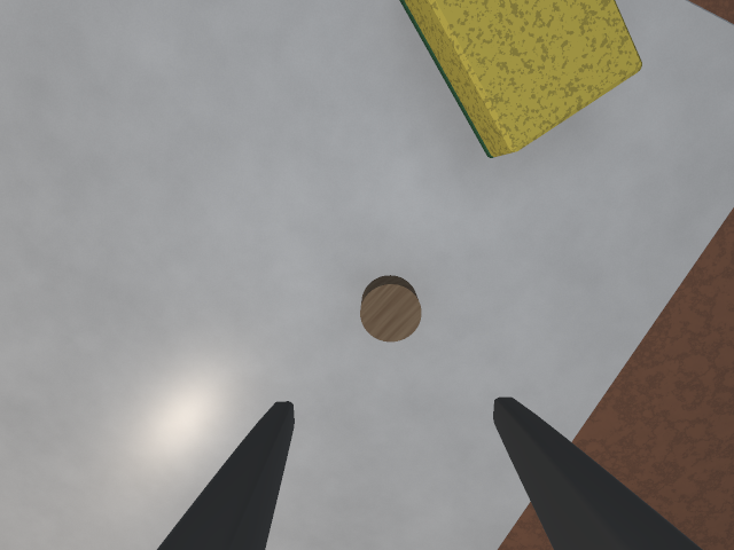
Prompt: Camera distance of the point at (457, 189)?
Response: 20.8 cm

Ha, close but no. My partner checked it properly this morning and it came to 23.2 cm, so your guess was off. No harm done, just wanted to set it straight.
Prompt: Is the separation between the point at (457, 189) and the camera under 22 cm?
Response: no

